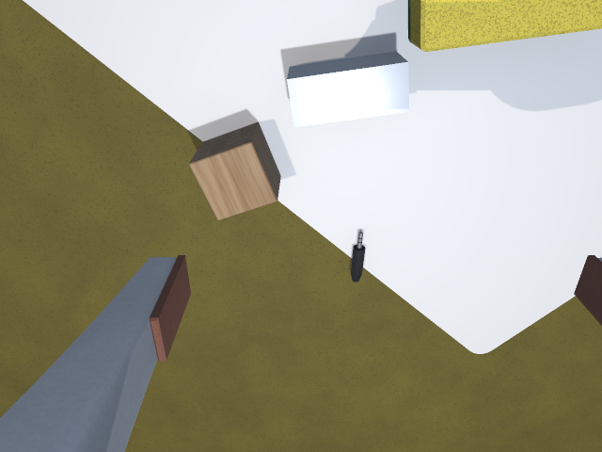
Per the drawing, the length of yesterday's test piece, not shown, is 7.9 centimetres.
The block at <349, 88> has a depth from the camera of 25 centimetres.
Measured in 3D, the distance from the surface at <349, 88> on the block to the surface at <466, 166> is 12 centimetres.
